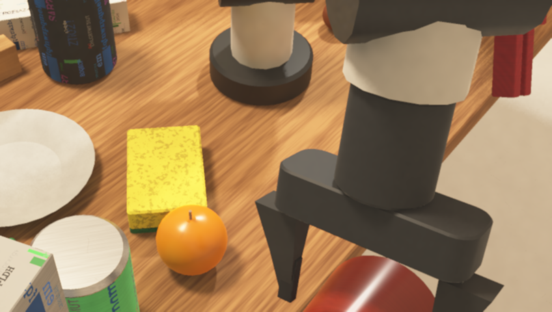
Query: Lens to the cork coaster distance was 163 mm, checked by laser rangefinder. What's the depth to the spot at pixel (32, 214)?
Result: 692 mm
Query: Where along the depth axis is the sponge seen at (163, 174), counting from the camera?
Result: 711 mm
